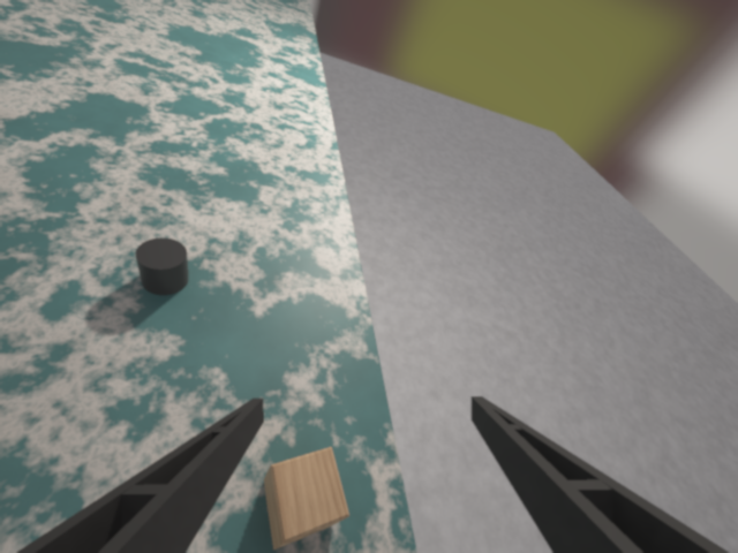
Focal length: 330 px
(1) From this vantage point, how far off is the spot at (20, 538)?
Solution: approximately 17 centimeters
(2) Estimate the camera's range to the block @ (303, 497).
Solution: approximately 19 centimeters
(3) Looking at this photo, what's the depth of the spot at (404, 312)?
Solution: approximately 166 centimeters
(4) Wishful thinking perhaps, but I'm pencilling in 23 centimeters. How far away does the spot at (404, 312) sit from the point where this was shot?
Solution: approximately 166 centimeters
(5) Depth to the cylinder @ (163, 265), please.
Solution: approximately 27 centimeters
